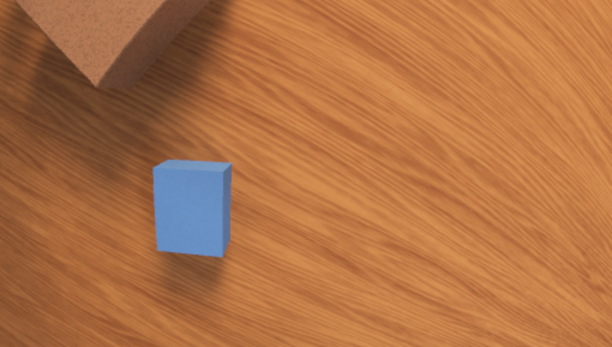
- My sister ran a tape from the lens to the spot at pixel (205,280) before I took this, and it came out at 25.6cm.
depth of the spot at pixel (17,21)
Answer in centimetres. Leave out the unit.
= 20.4
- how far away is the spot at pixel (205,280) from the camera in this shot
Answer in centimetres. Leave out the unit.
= 25.6
